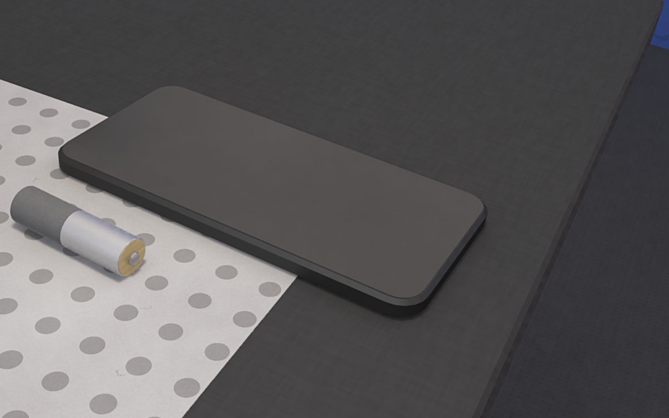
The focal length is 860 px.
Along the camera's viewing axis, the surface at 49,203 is 12 inches out.
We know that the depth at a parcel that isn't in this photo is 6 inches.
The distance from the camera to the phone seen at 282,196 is 13 inches.
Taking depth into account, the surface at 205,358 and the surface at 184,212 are 3 inches apart.
